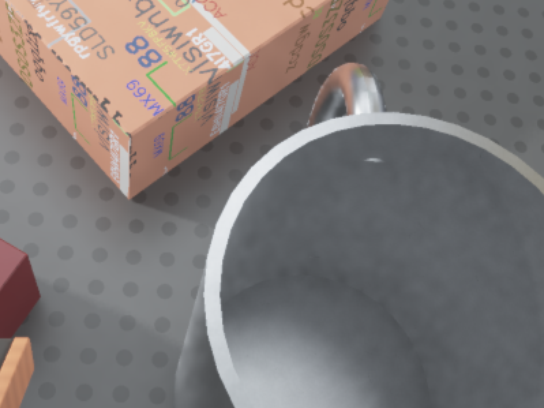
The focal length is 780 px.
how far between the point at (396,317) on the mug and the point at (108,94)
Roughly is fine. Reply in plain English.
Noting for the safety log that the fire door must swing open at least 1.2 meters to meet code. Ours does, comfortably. I'd say 0.12 meters.
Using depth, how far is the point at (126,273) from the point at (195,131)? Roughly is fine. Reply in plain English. It's about 0.05 meters.
